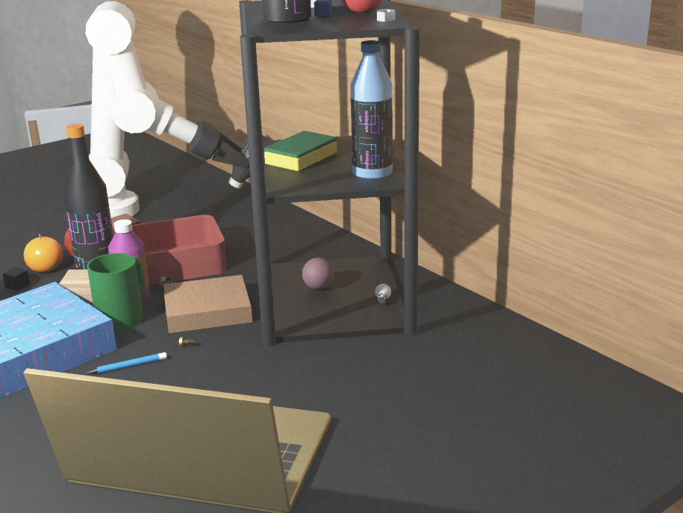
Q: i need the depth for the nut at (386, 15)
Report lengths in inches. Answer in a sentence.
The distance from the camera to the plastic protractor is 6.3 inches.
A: It's 53.8 inches away.
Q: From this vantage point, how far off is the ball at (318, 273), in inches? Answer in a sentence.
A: It's 64.2 inches away.
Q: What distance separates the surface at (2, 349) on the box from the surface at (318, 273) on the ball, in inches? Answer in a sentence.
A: My estimate is 21 inches.
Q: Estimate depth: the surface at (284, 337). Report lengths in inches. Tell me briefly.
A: Maybe 59.7 inches.
